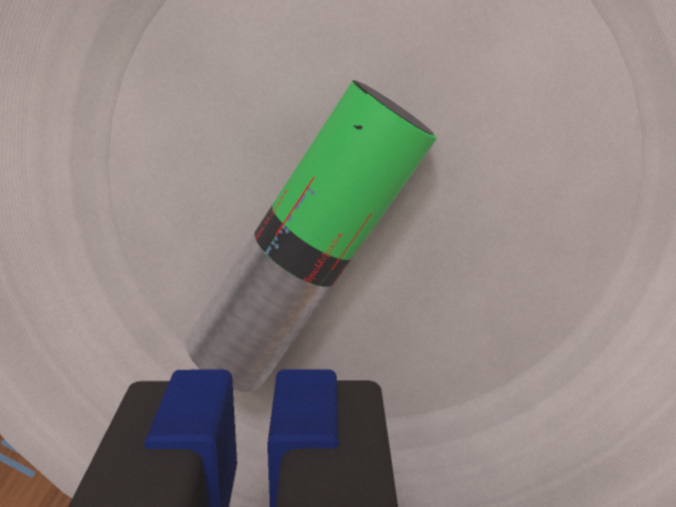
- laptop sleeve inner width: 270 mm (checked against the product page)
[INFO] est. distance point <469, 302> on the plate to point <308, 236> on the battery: 49 mm
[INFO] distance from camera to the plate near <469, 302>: 168 mm
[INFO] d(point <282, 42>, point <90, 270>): 69 mm
